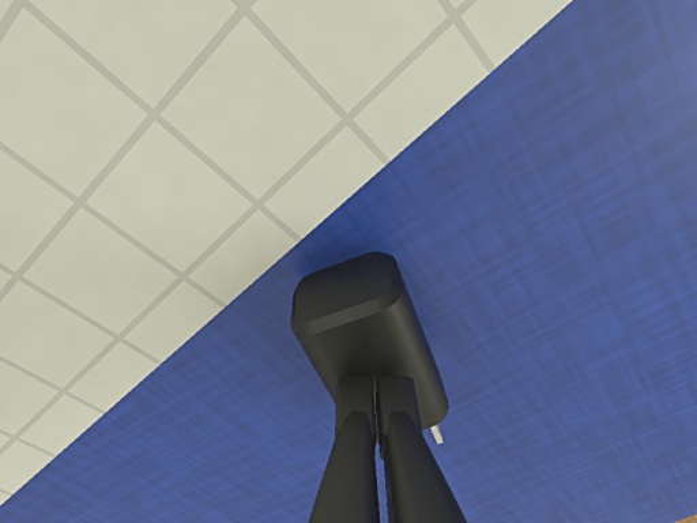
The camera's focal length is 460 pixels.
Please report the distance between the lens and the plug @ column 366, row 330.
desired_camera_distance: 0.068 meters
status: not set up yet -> 0.092 meters
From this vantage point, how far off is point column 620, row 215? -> 0.106 meters
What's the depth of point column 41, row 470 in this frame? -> 0.142 meters
